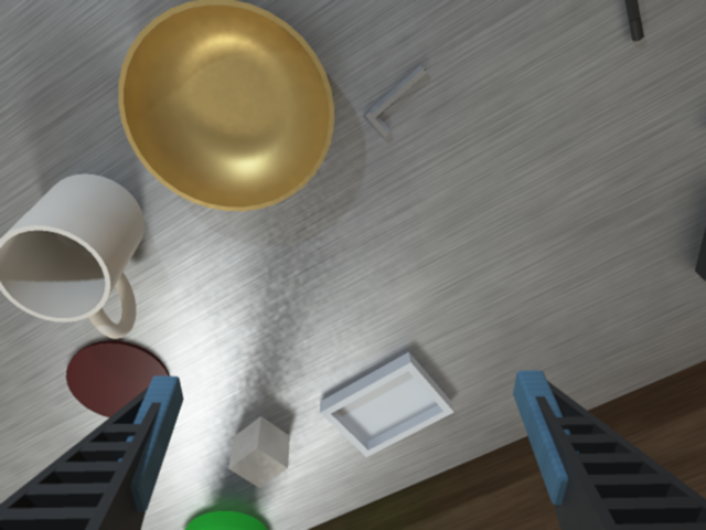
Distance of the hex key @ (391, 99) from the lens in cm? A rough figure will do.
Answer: 37 centimetres
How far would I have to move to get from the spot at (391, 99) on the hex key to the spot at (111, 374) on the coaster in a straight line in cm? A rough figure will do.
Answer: 32 centimetres
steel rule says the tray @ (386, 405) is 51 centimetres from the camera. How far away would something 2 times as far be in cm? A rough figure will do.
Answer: 102 centimetres
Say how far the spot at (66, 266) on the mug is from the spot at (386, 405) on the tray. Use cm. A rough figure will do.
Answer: 28 centimetres
